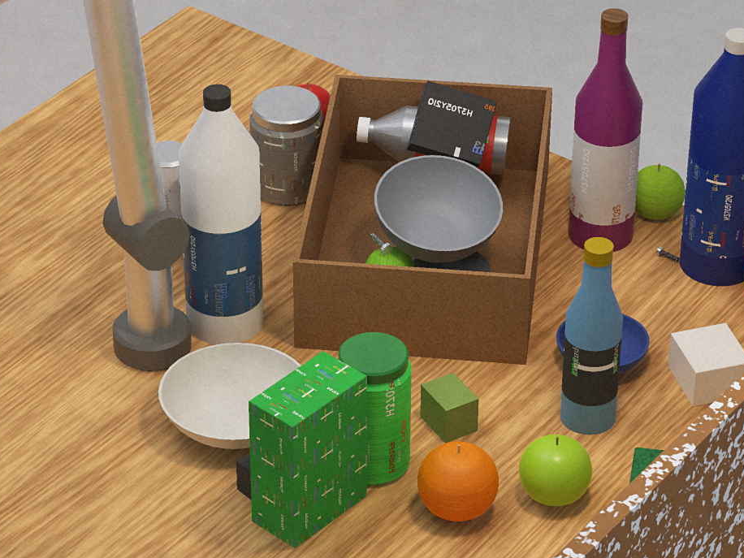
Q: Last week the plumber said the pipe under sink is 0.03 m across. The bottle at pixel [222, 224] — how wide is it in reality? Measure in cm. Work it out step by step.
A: Depth ≈ 315.5 cm
Edges: (181, 215), (260, 212)
Apparent span = sqrt((260 - 181)^2 + (215 - 212)^2) = 79 px
Focal length ≈ 2880 px
Real span = depth * apparent span / focal length = 315.5 * 79 / 2880 = 8.7 cm
